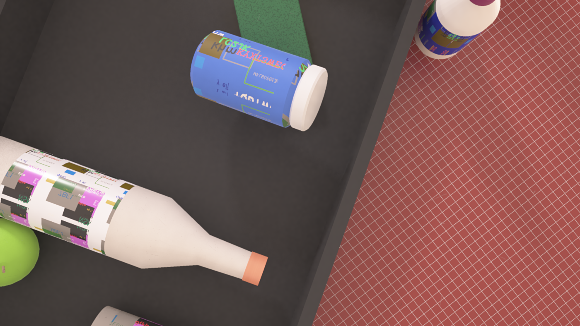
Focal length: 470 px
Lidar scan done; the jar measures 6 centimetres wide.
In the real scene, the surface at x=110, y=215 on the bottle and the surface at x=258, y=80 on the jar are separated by 18 centimetres, point to point.
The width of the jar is 6 centimetres.
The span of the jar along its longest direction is 12 centimetres.
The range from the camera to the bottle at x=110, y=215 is 42 centimetres.
